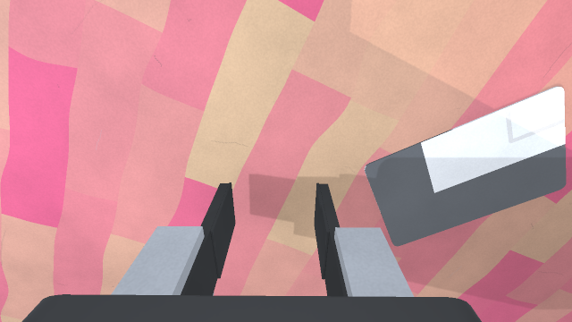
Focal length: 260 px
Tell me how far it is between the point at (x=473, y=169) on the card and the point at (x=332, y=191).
About 66 millimeters, straight-line.
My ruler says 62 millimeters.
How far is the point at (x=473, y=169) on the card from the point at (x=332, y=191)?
I get 62 millimeters.
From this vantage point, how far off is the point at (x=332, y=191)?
That's 117 millimeters.
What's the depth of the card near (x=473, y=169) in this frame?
It's 113 millimeters away.
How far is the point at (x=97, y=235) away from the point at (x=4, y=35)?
I get 88 millimeters.
